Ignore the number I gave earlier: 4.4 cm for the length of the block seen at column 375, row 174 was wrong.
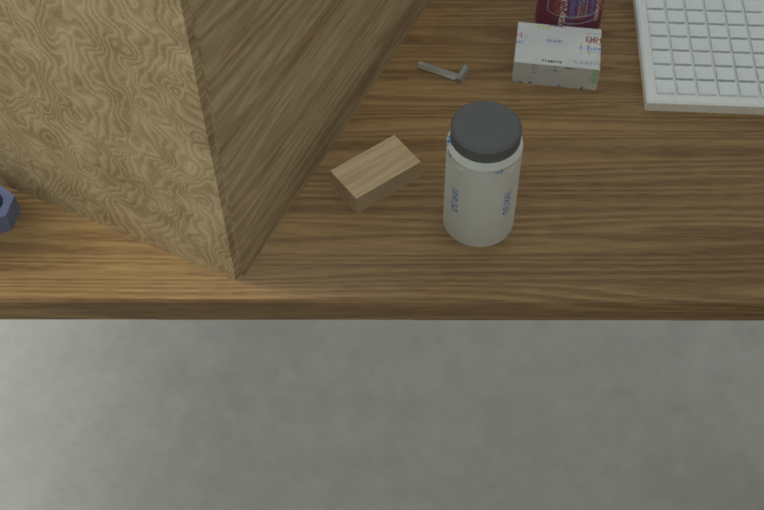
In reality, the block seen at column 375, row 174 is 4.4 cm wide.
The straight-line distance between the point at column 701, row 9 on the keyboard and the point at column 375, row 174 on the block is 38.1 cm.
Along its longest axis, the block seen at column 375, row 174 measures 7.4 cm.
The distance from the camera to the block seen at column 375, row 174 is 98.8 cm.
